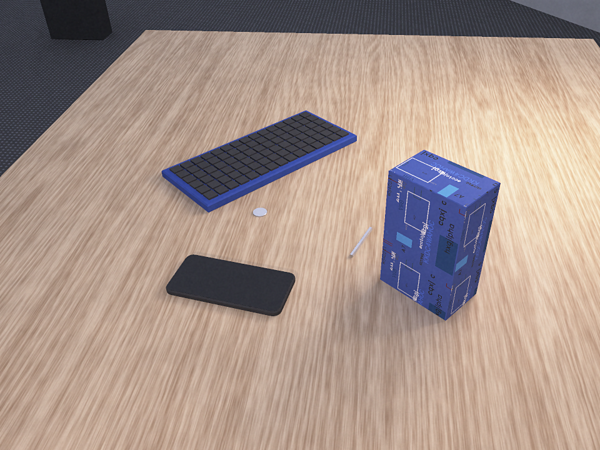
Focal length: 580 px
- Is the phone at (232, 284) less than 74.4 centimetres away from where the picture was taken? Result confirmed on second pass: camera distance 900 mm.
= No.
